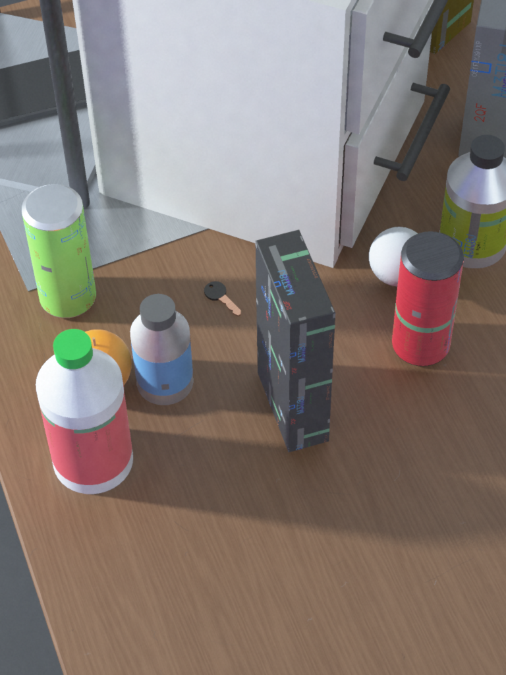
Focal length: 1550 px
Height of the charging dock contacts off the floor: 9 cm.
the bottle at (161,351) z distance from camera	132 cm
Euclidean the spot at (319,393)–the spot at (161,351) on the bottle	14 cm
